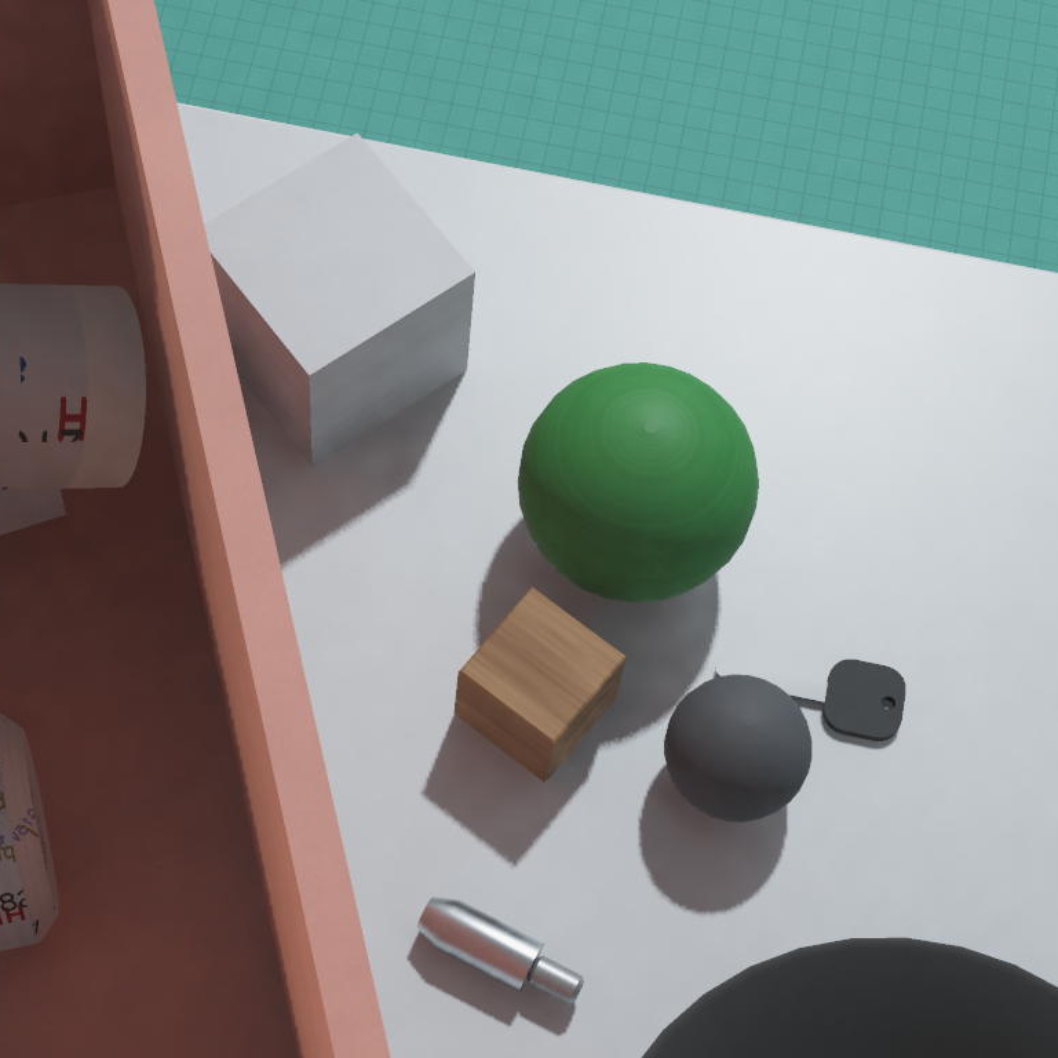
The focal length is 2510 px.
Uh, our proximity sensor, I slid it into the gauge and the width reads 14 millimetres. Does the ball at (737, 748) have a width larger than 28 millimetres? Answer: yes
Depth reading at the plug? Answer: Maybe 660 millimetres.
